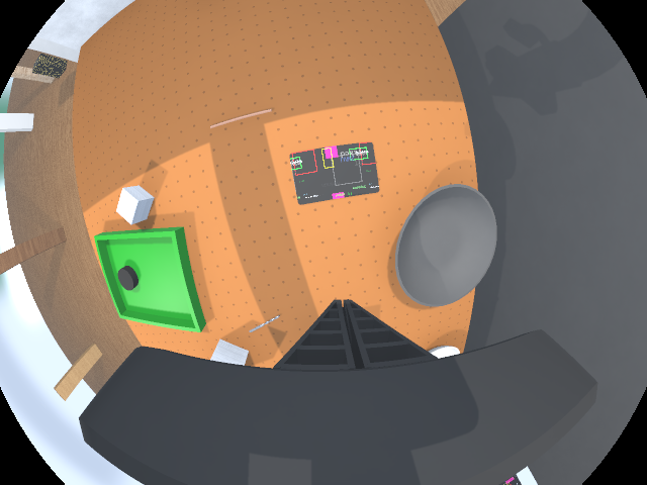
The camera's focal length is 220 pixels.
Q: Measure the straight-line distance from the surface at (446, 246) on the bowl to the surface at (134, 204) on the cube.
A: 367 mm or so.
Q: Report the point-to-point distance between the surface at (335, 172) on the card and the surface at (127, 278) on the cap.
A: About 308 mm, straight-line.
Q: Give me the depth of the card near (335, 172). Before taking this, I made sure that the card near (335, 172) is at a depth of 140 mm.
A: The camera is 140 mm from the card near (335, 172).
